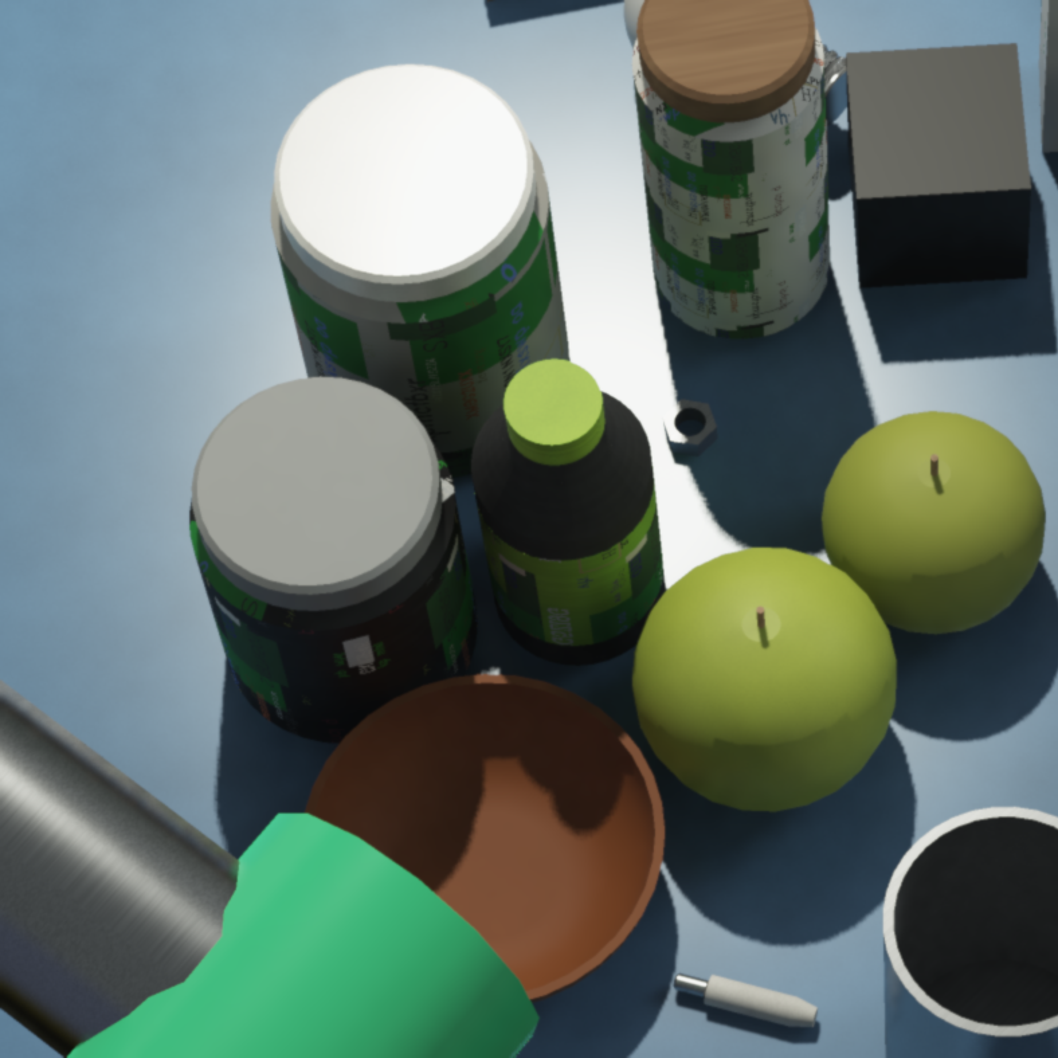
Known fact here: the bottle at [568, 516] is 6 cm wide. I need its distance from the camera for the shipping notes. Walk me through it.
Real size ≈ 6.0 cm (your figure)
Endpoints: (480, 522), (657, 501)
Size in pixels = √((657 − 480)² + (522 − 501)²) = 178 px
Focal length ≈ 4530 px
Depth = focal length × real size / size in pixels = 4530 × 6.0 / 178 = 152.7 cm
